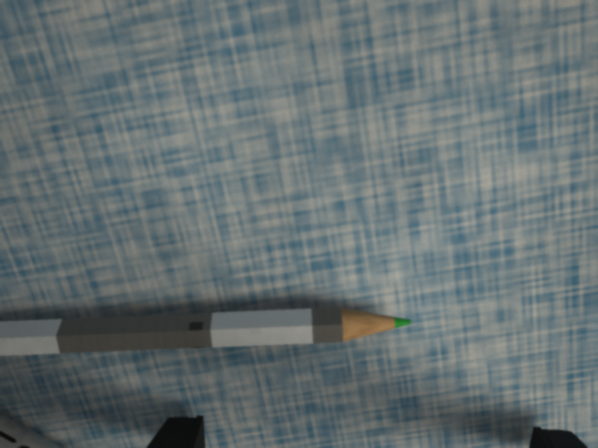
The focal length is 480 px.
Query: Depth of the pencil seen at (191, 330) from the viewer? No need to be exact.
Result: The camera is 4 inches from the pencil seen at (191, 330).
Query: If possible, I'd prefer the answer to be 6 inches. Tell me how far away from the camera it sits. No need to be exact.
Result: Close to 4 inches.
